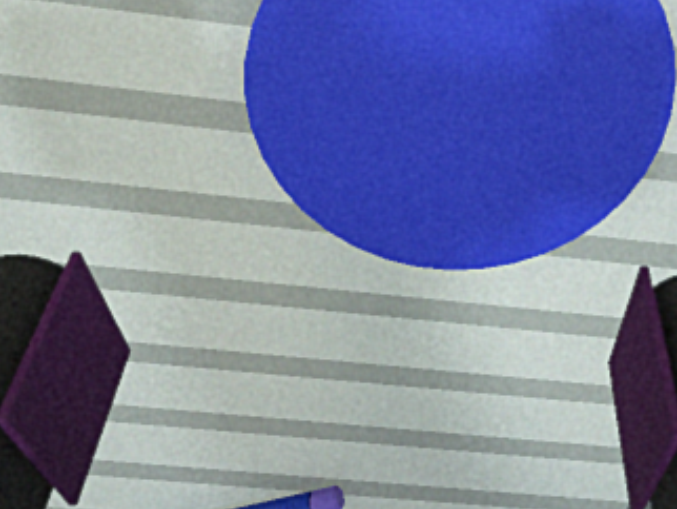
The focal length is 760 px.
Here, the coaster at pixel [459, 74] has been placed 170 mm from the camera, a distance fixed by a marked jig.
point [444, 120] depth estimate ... 178 mm
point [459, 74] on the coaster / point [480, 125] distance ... 14 mm
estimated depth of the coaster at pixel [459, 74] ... 170 mm
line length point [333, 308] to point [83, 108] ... 85 mm
